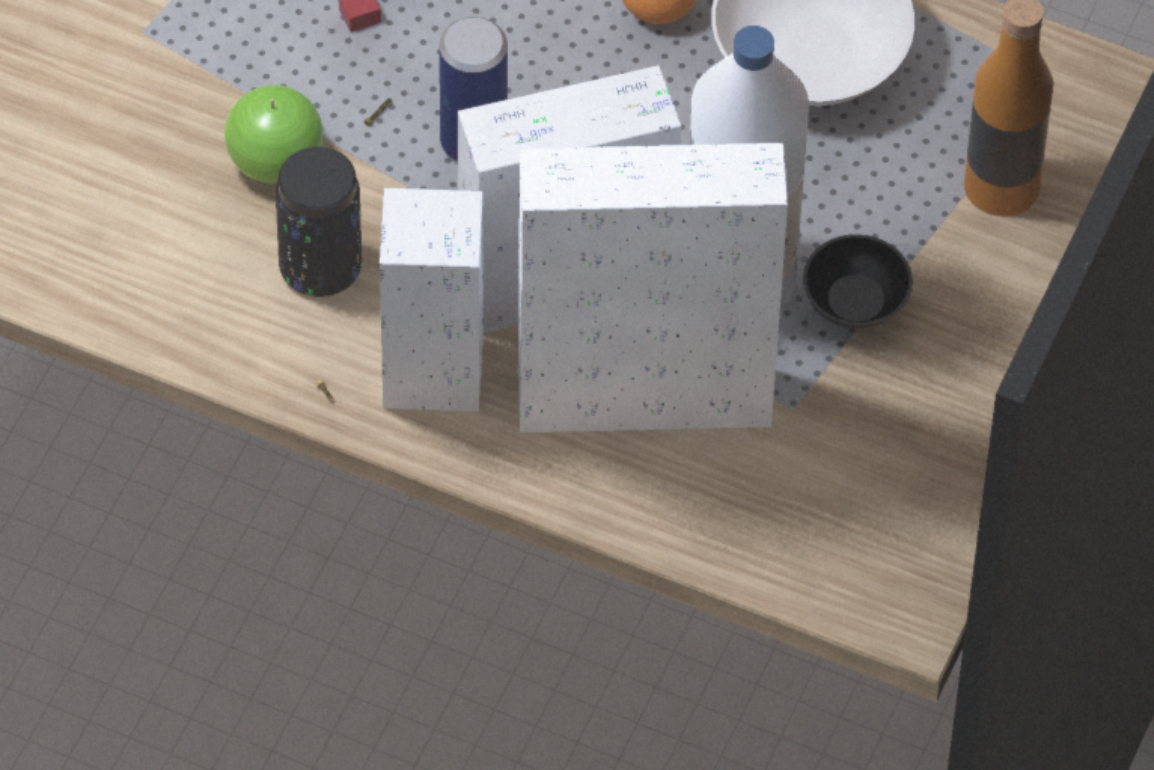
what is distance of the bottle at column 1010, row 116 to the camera roughly 4.69 meters
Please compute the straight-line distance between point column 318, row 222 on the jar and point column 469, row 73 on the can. roughly 0.17 meters
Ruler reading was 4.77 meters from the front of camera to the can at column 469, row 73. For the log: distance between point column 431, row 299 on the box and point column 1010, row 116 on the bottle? roughly 0.48 meters
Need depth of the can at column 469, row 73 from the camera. 4.77 meters
